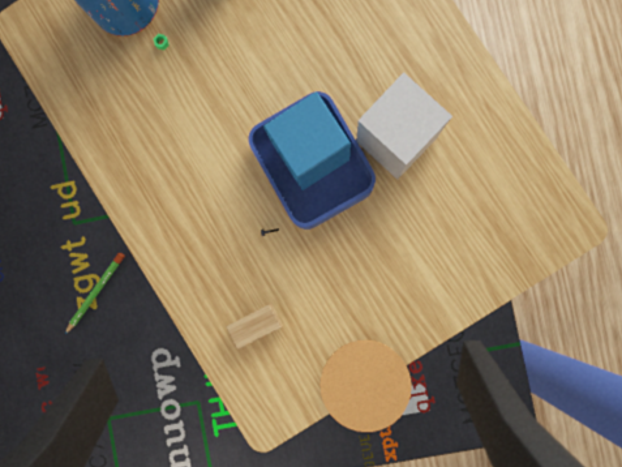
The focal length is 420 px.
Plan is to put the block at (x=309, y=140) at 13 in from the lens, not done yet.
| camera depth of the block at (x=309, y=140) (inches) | 14.7 |
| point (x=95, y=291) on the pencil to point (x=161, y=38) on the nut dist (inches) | 10.6 |
